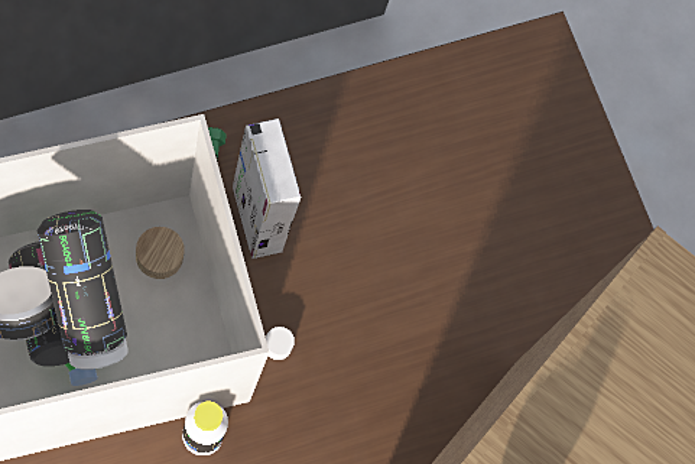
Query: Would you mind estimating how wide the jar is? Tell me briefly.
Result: Close to 0.06 meters.
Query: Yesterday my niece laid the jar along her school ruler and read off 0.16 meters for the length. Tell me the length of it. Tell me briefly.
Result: 0.16 meters end to end.
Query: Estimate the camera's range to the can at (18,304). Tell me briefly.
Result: 1.54 meters from the camera.
